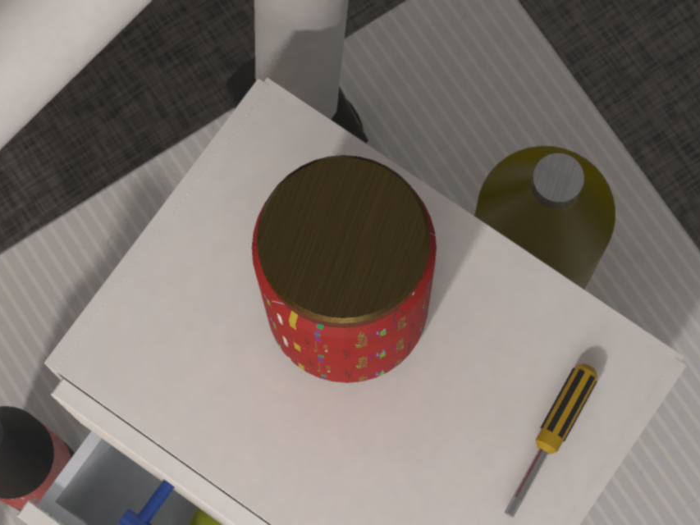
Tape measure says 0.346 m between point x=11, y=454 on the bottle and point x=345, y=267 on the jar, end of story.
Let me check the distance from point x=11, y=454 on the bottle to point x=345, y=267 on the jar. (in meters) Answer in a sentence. It comes to 0.346 m.
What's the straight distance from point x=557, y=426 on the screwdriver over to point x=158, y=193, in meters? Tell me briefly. 0.443 m
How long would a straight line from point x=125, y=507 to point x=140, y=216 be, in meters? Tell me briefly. 0.23 m
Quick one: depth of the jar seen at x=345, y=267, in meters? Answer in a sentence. It's 0.728 m away.
